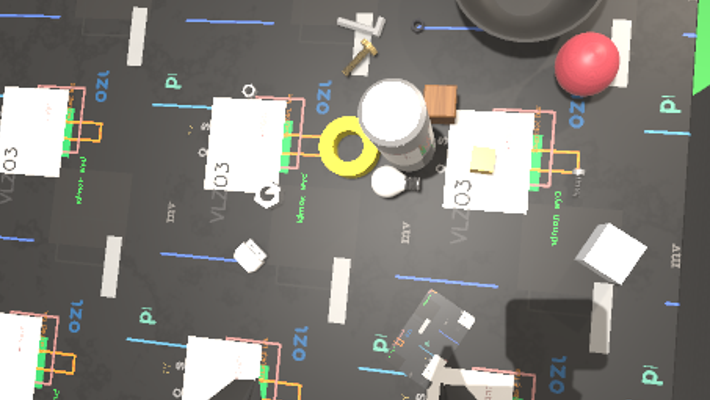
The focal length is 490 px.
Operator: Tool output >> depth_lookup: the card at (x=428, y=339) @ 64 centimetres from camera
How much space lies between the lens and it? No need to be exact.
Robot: 64 centimetres, going by the figure you gave.
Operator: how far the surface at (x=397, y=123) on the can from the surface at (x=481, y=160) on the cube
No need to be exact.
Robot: 18 centimetres
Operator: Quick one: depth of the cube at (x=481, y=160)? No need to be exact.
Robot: 62 centimetres from the camera.
